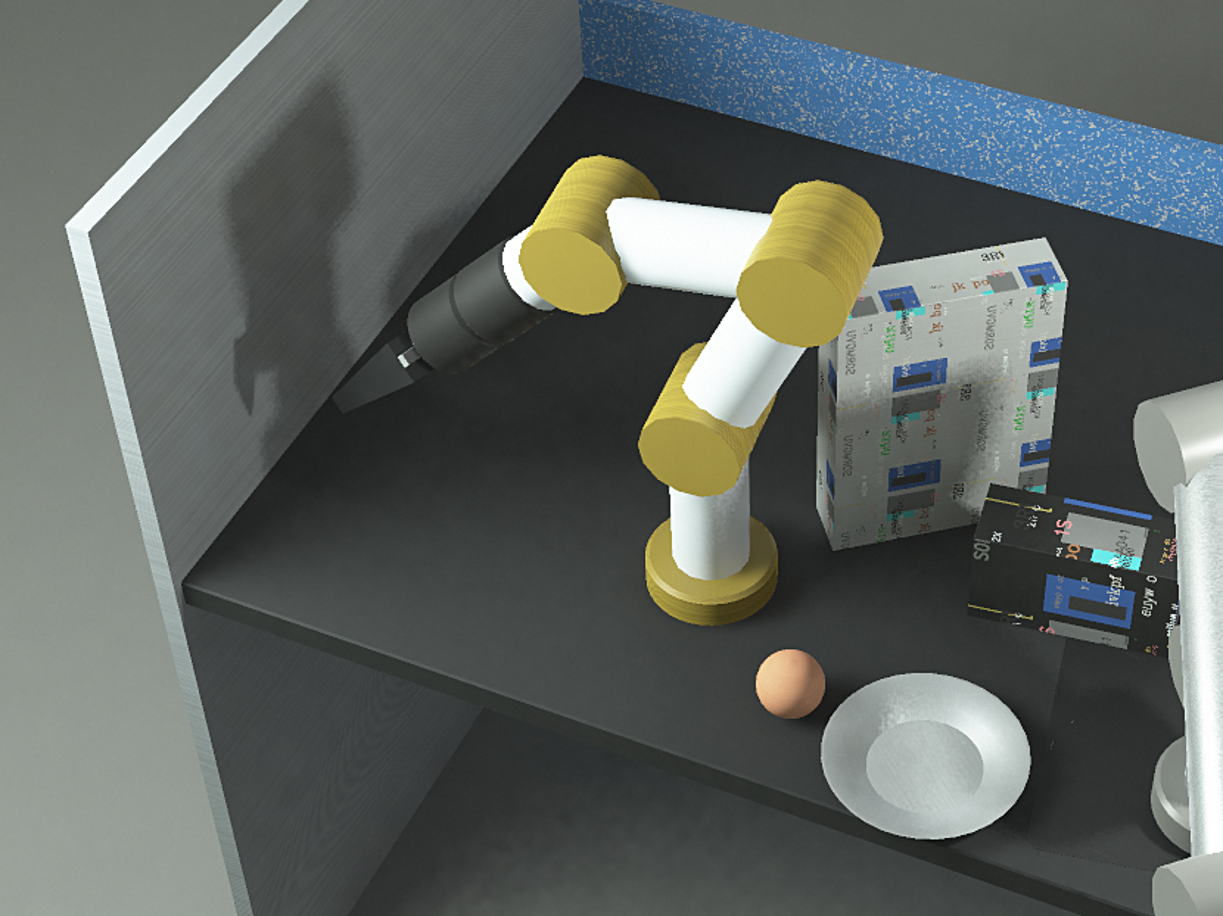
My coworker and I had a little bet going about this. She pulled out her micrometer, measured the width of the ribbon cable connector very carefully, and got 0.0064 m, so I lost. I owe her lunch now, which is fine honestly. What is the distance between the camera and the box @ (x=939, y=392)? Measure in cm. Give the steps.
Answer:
True size ≈ 20.4 cm
Opposite edges: (819, 414), (1057, 373)
Size in the image = √((1057 − 819)² + (414 − 373)²) = 242 px
Focal length ≈ 2580 px
Distance from the camera = focal length × true size / size in the image = 2580 × 20.4 / 242 = 217.5 cm
